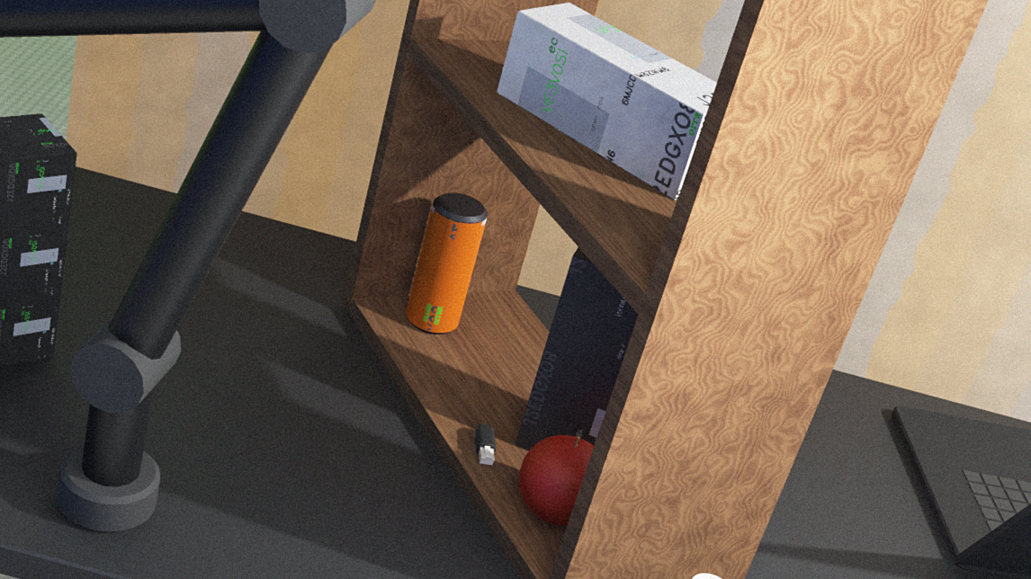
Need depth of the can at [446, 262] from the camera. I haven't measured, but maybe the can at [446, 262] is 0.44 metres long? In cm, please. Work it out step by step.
Physical span ~ 14.1 cm
Edges: (429, 333), (463, 194)
Span in the image = sqrt((463 - 429)**2 + (333 - 194)**2) = 143 px
Focal length ~ 1540 px
Distance from the camera = focal length * physical span / span in the image = 1540 * 14.1 / 143 = 151.8 cm
